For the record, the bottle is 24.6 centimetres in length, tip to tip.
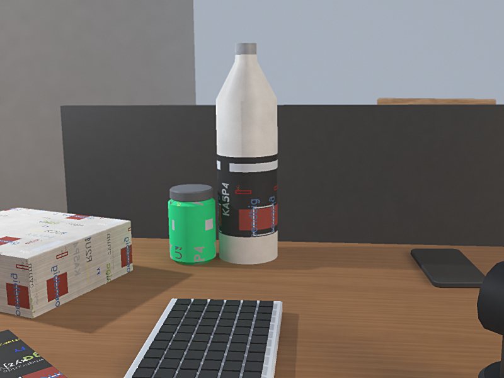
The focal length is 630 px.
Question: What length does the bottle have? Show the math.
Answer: Actual span ≈ 24.6 cm (as stated)
No estimate is needed, so the answer is 24.6 cm.
